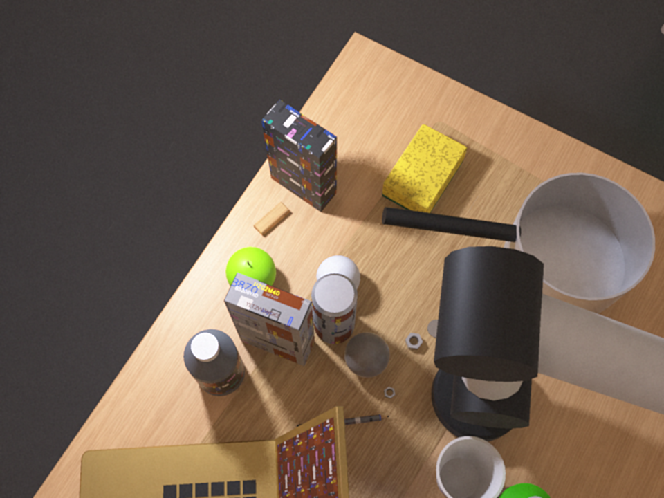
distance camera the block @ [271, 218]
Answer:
~1070 mm
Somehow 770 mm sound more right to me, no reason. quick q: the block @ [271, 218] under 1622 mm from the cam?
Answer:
Yes
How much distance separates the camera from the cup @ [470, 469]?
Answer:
~957 mm
